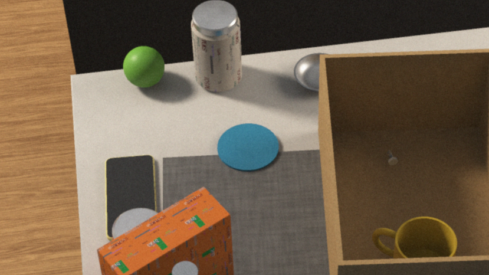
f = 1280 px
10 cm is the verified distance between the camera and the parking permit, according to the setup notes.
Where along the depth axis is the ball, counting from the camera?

203 cm

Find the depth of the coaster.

198 cm

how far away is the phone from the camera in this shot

193 cm

